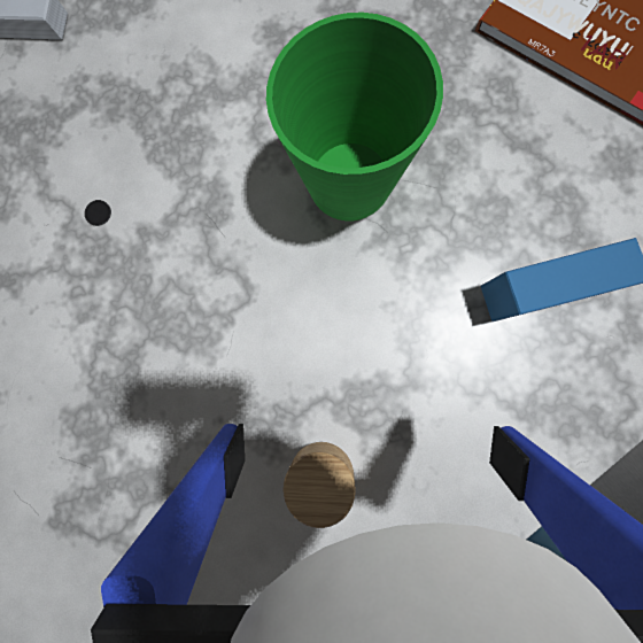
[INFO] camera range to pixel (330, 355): 23 cm
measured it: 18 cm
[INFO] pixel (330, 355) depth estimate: 18 cm
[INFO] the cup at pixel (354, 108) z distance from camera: 17 cm
